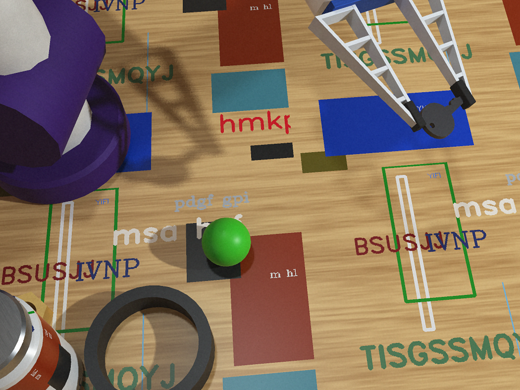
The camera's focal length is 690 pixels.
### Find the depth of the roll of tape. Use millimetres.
543 millimeters

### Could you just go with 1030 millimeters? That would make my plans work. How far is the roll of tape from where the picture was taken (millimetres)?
543 millimeters

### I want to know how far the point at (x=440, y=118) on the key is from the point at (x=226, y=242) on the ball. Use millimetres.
191 millimeters

